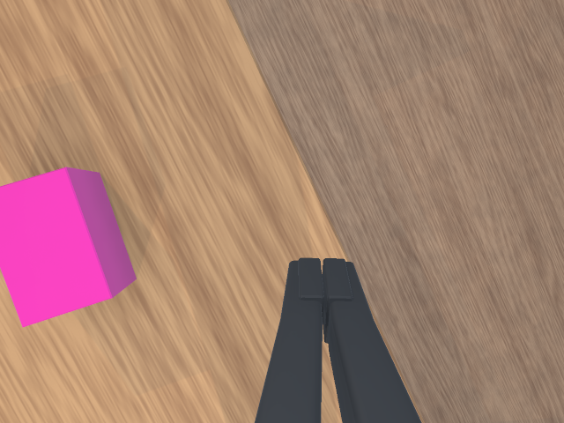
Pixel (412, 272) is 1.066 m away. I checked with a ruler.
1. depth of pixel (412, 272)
1.066 m
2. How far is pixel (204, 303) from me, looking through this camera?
approx. 0.267 m
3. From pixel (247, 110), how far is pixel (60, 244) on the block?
approx. 0.147 m
